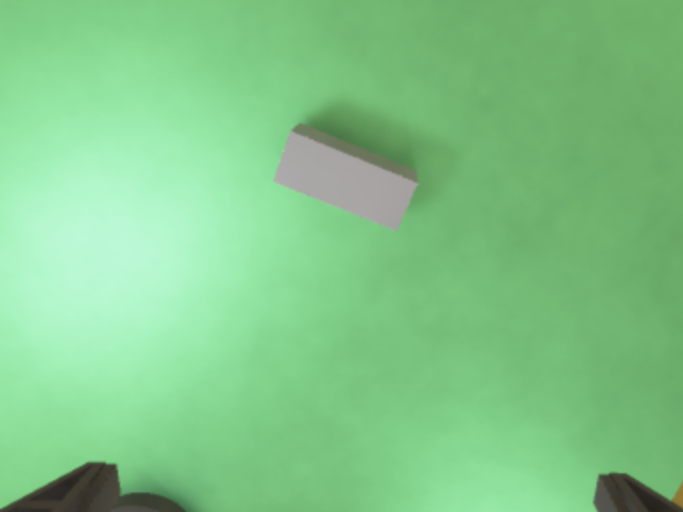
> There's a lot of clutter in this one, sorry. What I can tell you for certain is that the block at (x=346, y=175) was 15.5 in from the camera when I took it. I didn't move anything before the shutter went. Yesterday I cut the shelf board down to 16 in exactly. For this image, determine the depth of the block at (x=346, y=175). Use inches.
15.5
